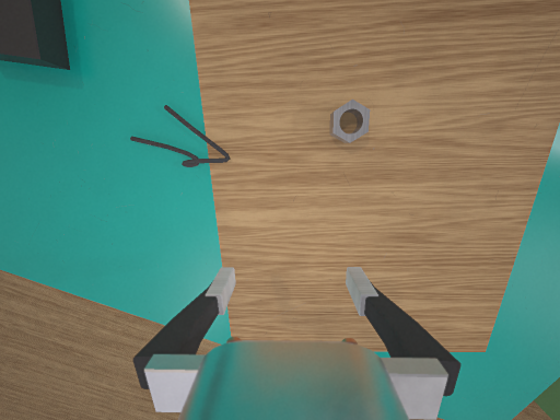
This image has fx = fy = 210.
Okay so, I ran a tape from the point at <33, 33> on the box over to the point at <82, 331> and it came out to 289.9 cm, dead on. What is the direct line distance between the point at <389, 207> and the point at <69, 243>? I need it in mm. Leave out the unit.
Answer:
426
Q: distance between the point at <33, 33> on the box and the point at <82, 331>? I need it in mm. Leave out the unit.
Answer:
2899
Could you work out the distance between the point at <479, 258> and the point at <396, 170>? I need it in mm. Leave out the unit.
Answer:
167
